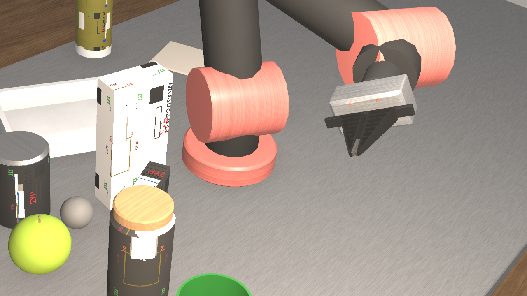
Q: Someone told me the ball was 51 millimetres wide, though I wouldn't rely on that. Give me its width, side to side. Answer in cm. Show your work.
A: Distance from the camera: about 104.9 cm
Opposite edges: (59, 212), (93, 212)
Span in pixels = 93 - 59 = 34 px
Focal length: about 820 px
True span = distance from the camera * span in pixels / focal length = 104.9 * 34 / 820 = 4.3 cm
